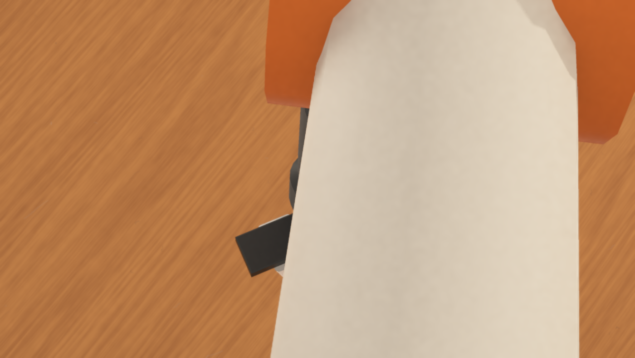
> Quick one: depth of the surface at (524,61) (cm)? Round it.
Looks like 26 centimetres.
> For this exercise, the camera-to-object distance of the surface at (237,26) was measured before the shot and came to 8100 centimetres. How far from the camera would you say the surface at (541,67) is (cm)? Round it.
I'd say 27 centimetres.
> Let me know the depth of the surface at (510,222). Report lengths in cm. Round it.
About 24 centimetres.
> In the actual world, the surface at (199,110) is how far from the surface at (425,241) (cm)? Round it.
Approximately 144 centimetres.
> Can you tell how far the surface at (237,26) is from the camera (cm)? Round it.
Roughly 170 centimetres. The 8100 centimetres figure must have the wrong number or unit.
